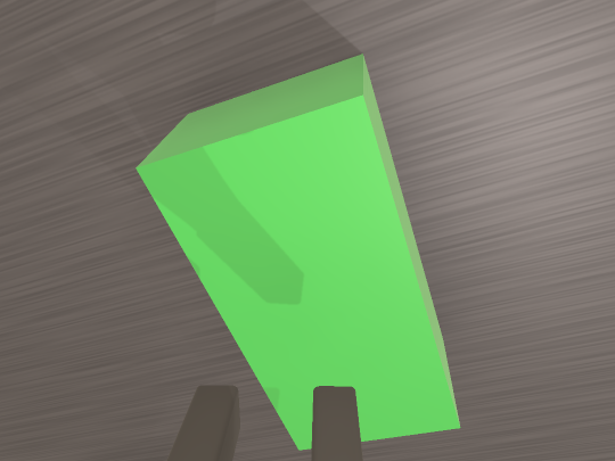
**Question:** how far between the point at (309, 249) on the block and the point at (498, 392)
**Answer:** 12.9 centimeters.

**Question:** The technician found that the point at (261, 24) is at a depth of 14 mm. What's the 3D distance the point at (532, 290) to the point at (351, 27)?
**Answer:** 11.1 centimeters.

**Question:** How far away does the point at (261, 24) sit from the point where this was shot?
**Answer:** Roughly 13.5 centimeters. The 14 mm figure must have the wrong number or unit.

